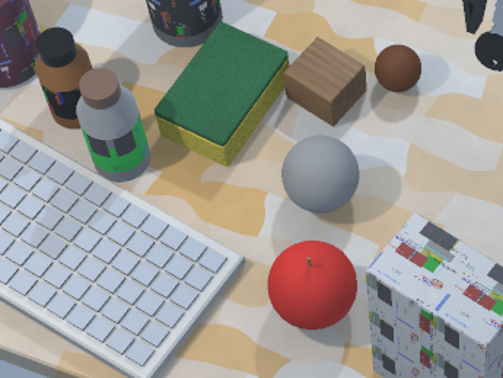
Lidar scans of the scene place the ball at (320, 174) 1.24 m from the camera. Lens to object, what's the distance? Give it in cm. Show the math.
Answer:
Depth ≈ 124.0 cm, as given
There's nothing to calculate: the depth is 124.0 cm.
